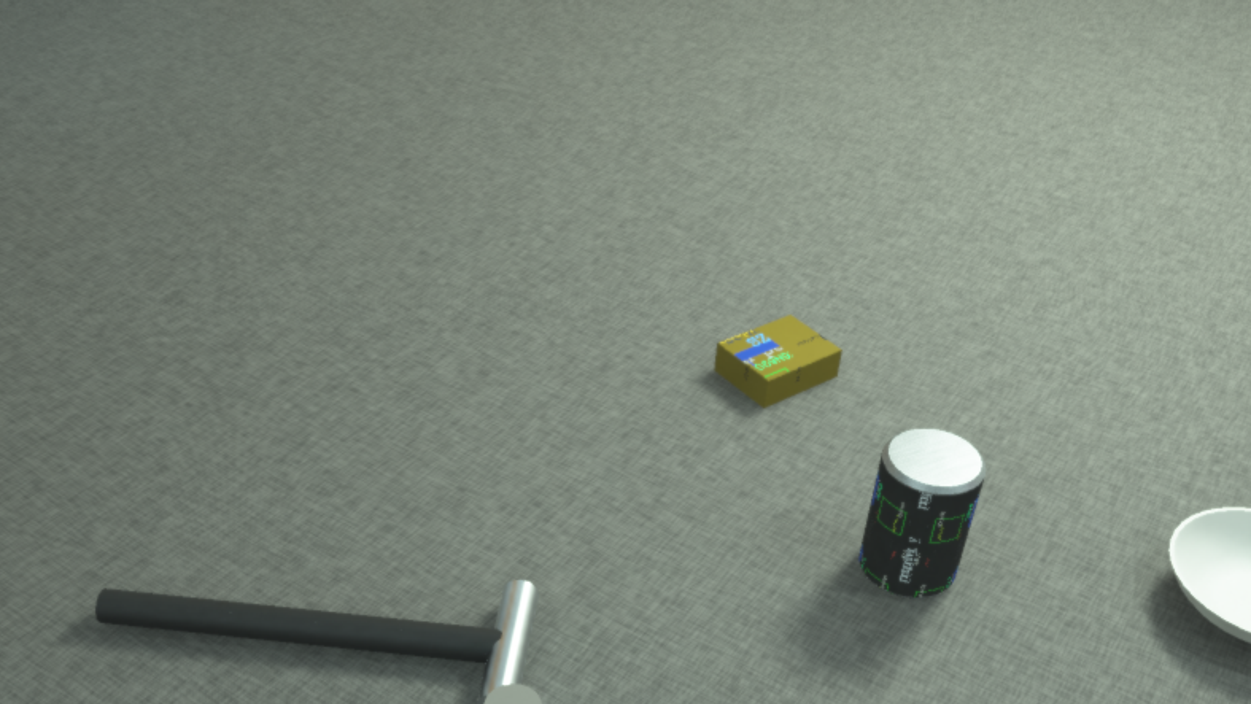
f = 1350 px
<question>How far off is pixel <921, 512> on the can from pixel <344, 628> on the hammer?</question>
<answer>About 41.4cm apart.</answer>
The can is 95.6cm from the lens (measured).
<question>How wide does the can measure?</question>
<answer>7.2cm wide.</answer>
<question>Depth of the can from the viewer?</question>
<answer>It's 95.6cm away.</answer>
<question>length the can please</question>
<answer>12.5cm end to end.</answer>
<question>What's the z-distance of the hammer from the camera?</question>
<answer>It's 93.8cm away.</answer>
